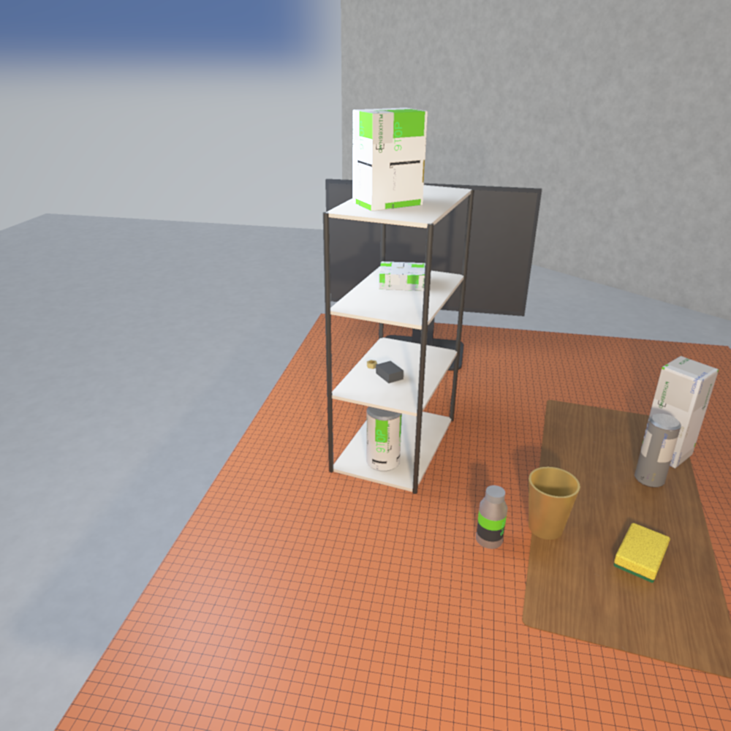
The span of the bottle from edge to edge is 4.3 centimetres.
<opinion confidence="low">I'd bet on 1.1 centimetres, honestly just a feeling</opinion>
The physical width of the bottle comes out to 4.3 centimetres.
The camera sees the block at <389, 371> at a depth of 114.5 centimetres.
